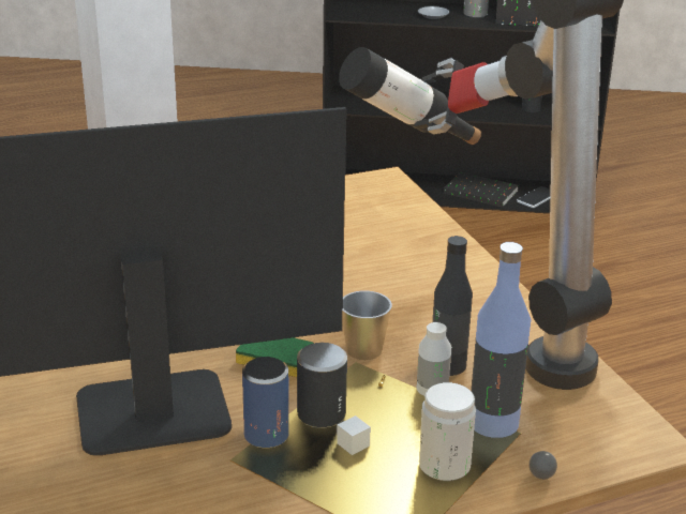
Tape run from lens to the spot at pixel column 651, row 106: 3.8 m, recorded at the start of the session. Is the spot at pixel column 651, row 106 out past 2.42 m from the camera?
Yes.
